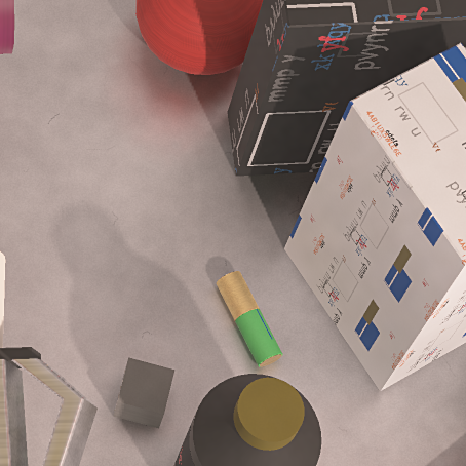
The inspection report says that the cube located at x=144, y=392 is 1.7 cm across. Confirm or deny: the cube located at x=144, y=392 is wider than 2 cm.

Nope.

